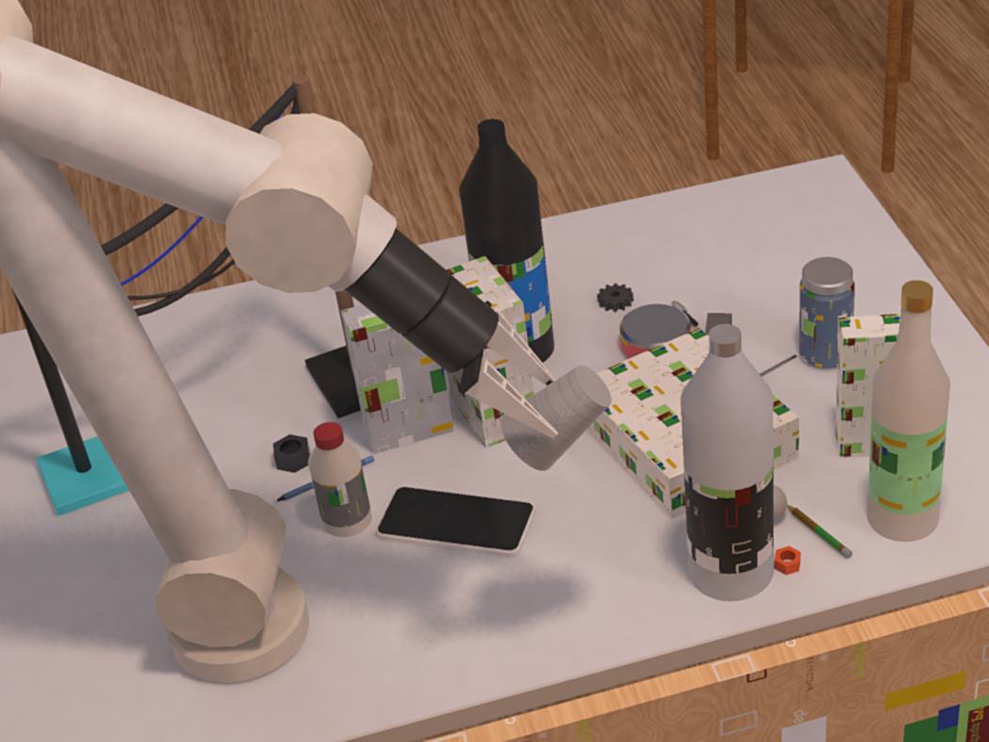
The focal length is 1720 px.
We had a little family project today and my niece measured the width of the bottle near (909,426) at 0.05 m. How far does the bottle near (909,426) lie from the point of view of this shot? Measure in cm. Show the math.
Actual size = 5.0 cm (given)
Opposite edges: (872, 408), (948, 412)
Size in the image = √((948 - 872)² + (412 - 408)²) = 76 px
Distance = focal length · actual size / size in the image = 1720 · 5.0 / 76 = 113.2 cm
